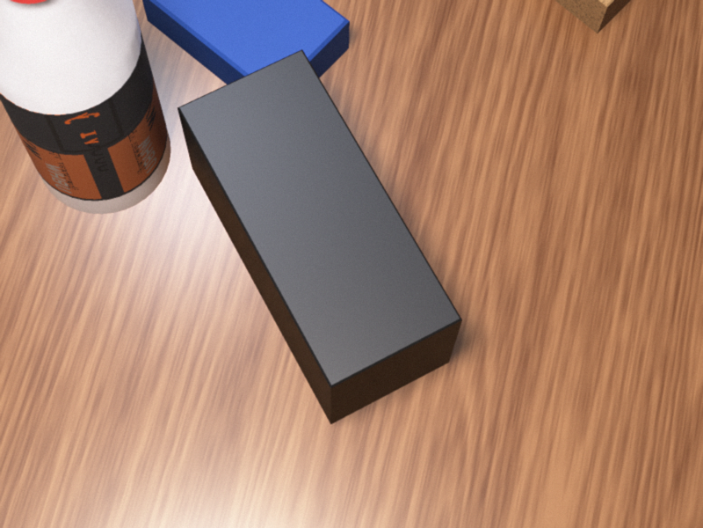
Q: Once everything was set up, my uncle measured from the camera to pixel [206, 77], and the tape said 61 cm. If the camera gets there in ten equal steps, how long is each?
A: 6.1 cm
